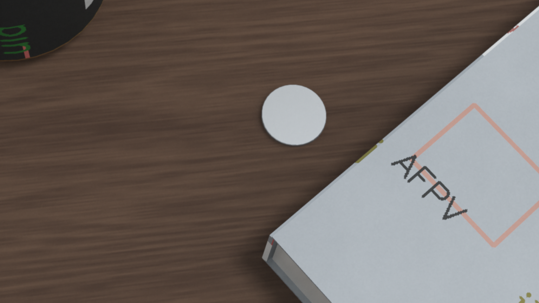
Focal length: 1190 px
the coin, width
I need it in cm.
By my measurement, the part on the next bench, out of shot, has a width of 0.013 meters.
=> 2.1 centimetres
